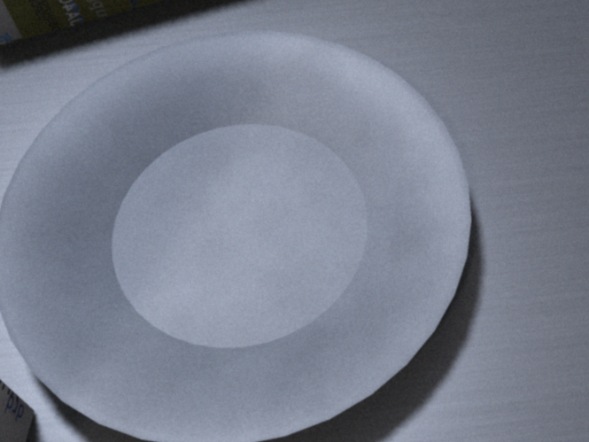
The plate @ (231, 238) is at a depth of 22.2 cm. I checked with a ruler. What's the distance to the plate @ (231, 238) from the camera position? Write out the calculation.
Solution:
Depth ≈ 22.2 cm (your figure)
There's nothing to calculate: the depth is 22.2 cm.
